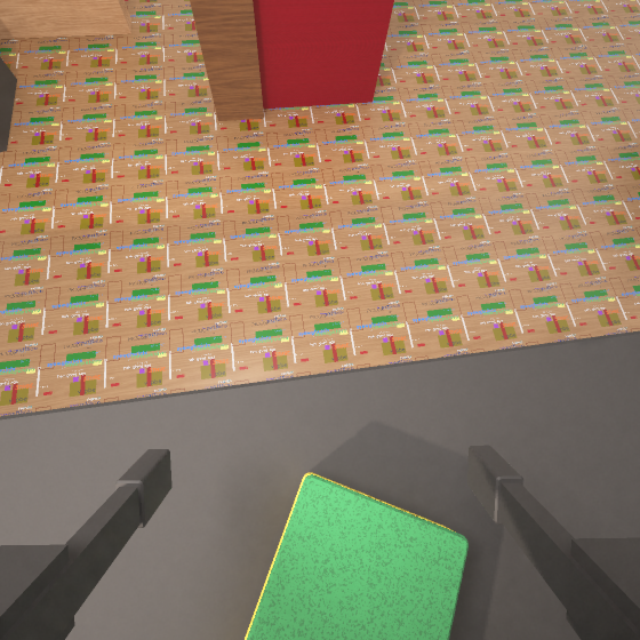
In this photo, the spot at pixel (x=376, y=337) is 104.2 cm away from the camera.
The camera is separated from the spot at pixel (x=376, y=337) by 104.2 cm.
